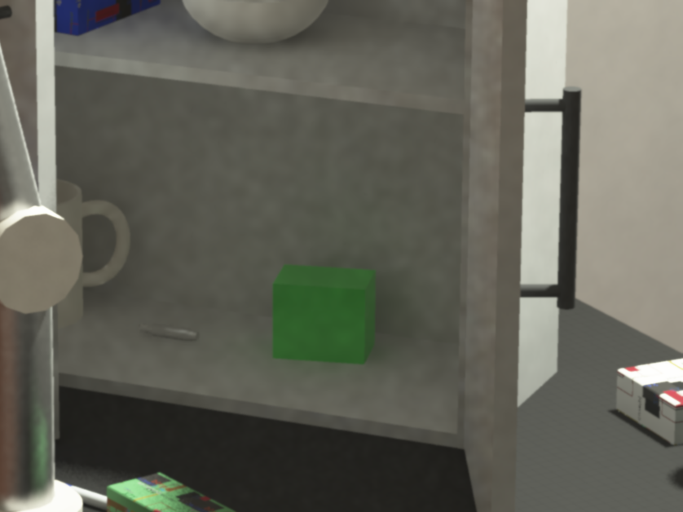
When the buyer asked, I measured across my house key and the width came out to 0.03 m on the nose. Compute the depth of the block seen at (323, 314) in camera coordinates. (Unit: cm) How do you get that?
Real size ≈ 7.0 cm
Edge pixels: (272, 311), (374, 317)
Size in pixels = √((374 - 272)² + (317 - 311)²) = 102 px
Focal length ≈ 4040 px
Distance from the camera = focal length × real size / size in pixels = 4040 × 7.0 / 102 = 277.3 cm
